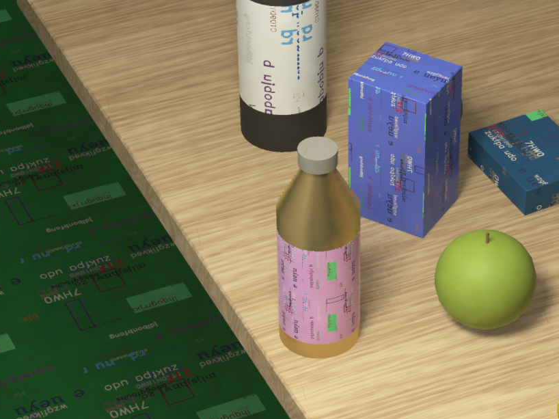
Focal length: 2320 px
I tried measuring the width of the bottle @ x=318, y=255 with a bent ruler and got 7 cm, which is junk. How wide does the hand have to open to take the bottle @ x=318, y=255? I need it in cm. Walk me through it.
Distance from the camera ~ 176.4 cm
Opposite edges: (277, 247), (359, 247)
Size in pixels = 359 - 277 = 82 px
Physical size = distance from the camera * size in pixels / focal length = 176.4 * 82 / 2320 = 6.2 cm
